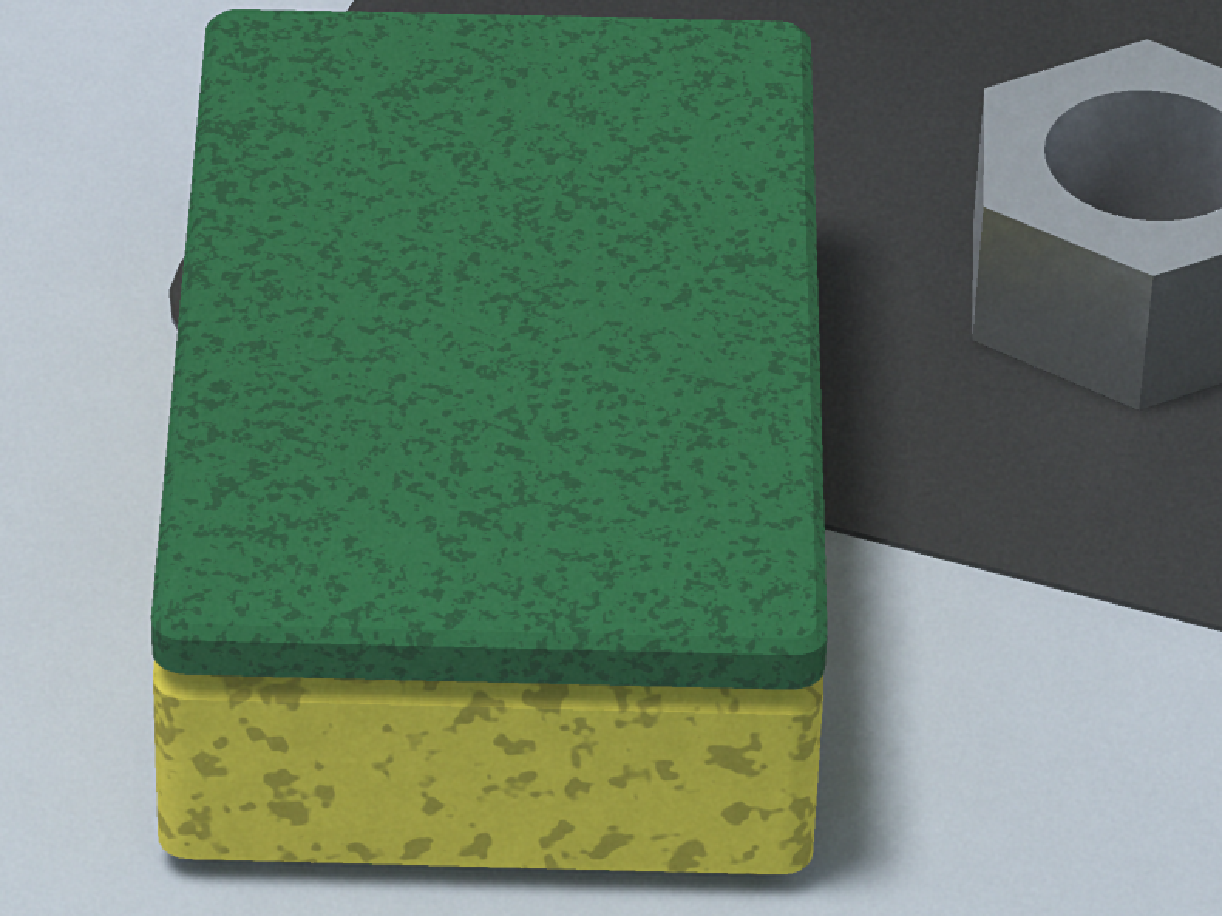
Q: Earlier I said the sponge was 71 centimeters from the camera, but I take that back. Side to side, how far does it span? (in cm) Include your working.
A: Depth ≈ 55.0 cm
Opposite edges: (169, 434), (821, 448)
Size in pixels = √((821 - 169)² + (448 - 434)²) = 652 px
Focal length ≈ 6220 px
True size = depth · size in pixels / focal length = 55.0 · 652 / 6220 = 5.8 cm
